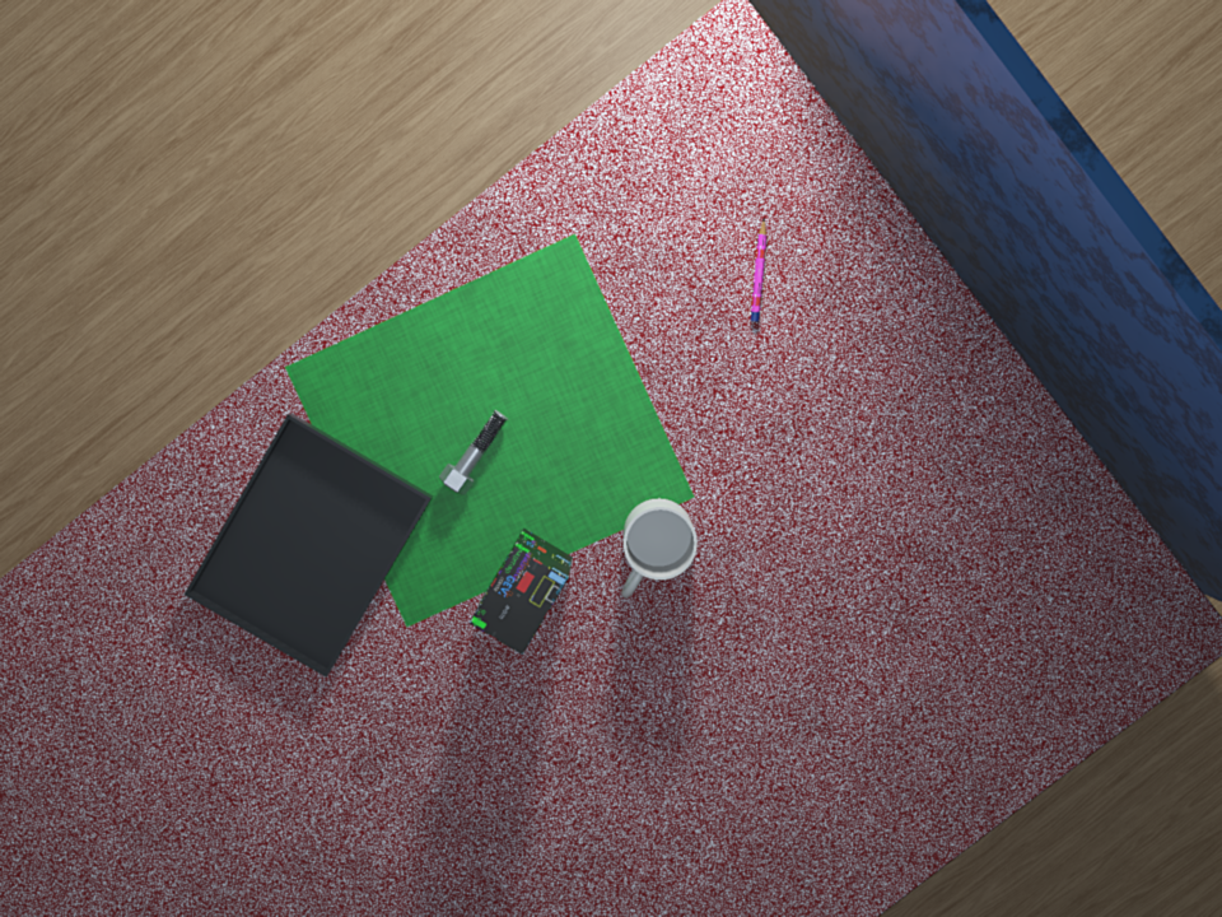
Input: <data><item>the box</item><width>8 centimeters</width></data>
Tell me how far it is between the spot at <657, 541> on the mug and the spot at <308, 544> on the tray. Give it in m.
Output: 0.48
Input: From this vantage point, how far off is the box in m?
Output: 2.11
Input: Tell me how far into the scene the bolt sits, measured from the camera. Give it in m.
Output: 2.28
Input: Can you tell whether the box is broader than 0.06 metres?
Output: yes
